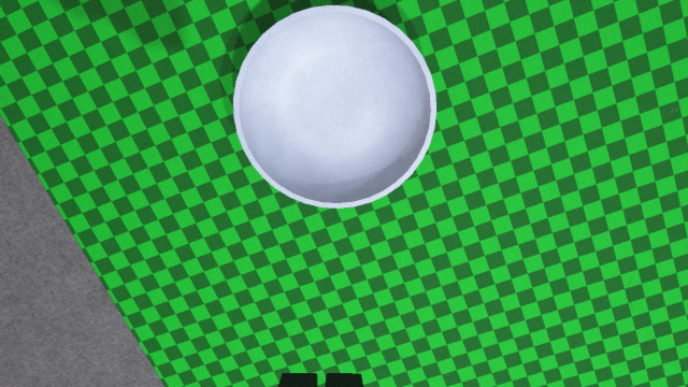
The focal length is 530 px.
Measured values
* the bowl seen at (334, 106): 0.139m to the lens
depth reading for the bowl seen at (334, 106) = 0.139m.
